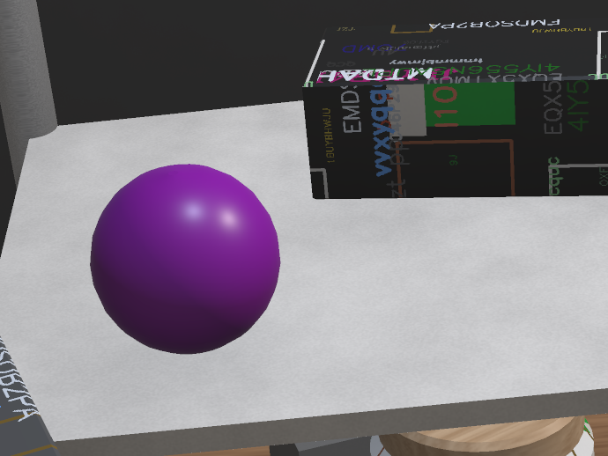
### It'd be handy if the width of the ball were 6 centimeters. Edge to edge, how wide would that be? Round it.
approx. 5 centimeters

